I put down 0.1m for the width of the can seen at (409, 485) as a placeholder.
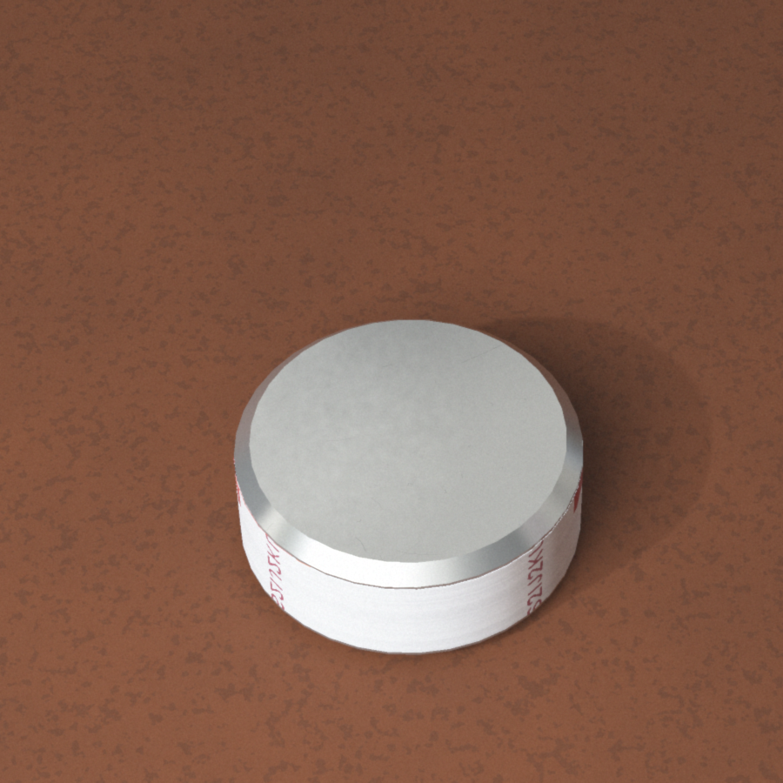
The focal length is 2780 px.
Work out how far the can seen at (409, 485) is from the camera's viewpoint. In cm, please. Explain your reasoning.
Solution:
True span ≈ 8.3 cm
Edge pixels: (237, 487), (581, 487)
Apparent span = 581 − 237 = 344 px
Distance = focal length × true span ÷ apparent span = 2780 × 8.3 ÷ 344 = 67.1 cm
